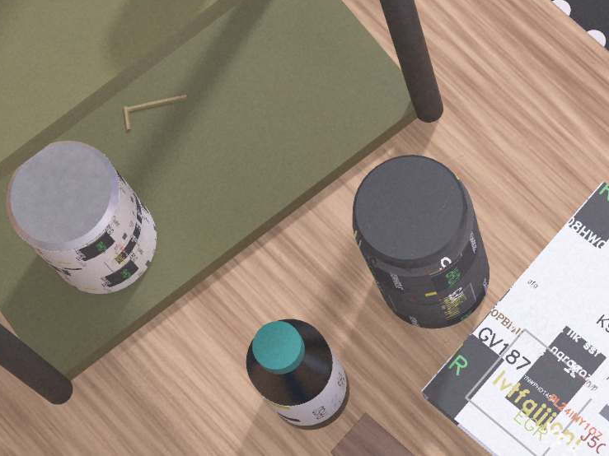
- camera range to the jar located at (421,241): 115 cm.
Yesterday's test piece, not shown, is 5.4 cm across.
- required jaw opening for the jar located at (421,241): 7 cm.
